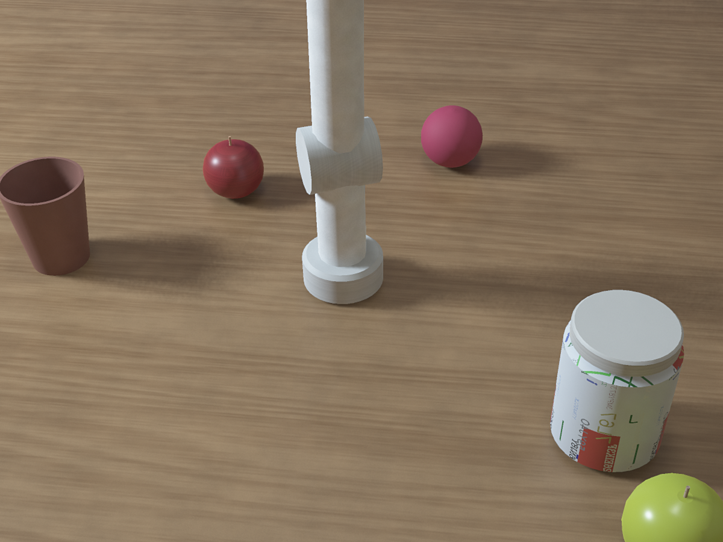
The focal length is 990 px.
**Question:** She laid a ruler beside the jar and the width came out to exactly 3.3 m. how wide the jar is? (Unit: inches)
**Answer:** It looks closer to 3.3 in, so I'd double-check that 3.3 m.

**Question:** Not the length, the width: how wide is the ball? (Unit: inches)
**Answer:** 2.5 in

